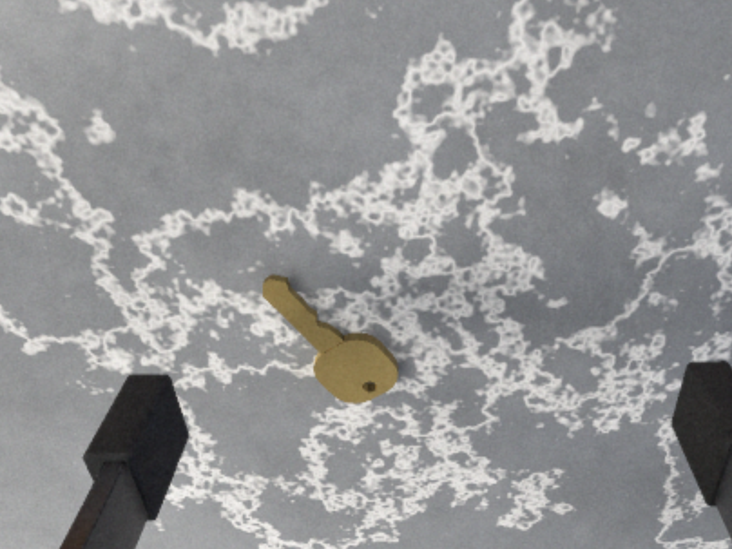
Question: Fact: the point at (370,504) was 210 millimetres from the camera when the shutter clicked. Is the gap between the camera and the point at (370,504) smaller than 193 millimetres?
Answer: nope

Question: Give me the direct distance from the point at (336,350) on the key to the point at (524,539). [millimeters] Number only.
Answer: 105

